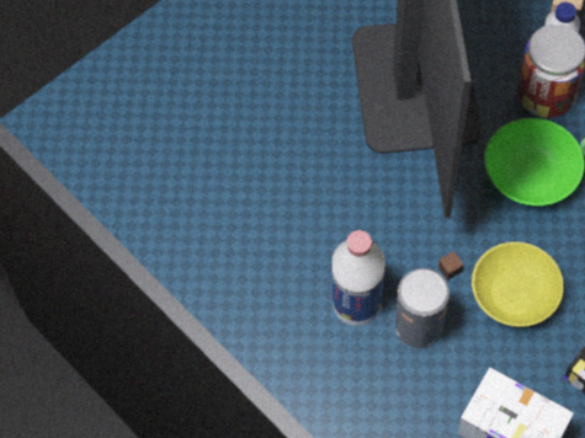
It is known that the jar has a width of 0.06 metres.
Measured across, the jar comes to 0.06 metres.
